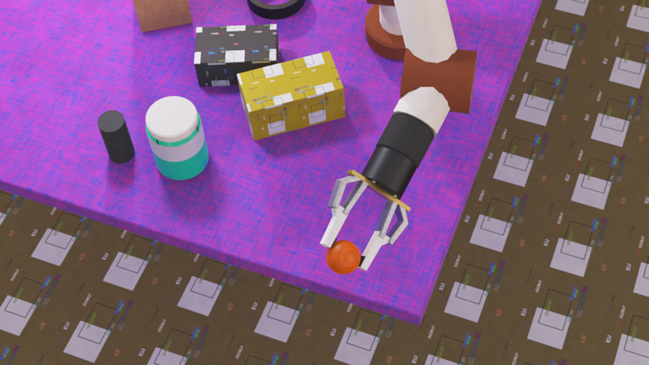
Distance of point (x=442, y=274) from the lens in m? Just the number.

2.41

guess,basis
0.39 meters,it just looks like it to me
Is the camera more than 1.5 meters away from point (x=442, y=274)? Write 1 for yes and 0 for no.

1

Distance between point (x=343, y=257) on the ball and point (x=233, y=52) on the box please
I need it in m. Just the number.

0.43

